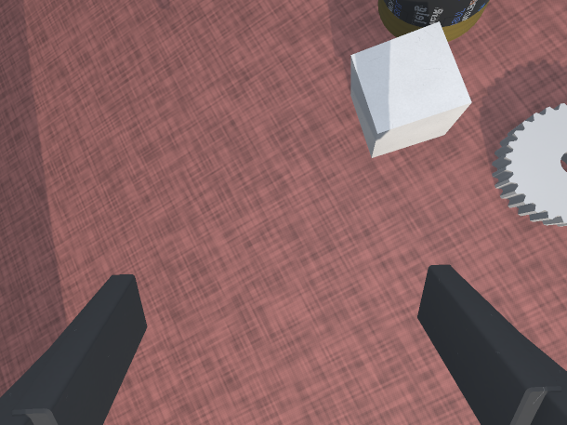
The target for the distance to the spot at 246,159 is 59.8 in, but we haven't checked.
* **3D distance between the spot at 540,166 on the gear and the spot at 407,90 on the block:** 2.8 in.
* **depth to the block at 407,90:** 5.4 in.
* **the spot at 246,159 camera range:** 7.6 in.
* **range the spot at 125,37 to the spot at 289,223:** 6.9 in.
